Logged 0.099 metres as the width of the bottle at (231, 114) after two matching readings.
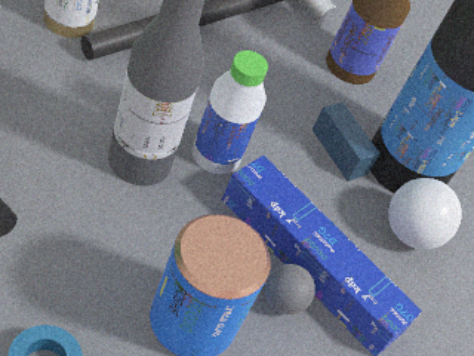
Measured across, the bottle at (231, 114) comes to 0.099 metres.
